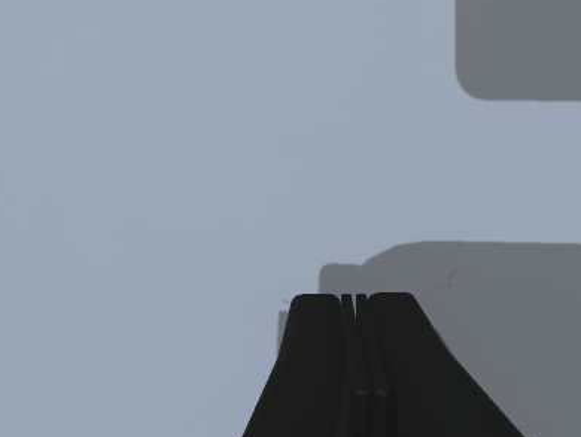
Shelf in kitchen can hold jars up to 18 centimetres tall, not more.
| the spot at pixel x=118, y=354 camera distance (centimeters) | 16.2 |
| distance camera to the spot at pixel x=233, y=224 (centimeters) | 15.6 |
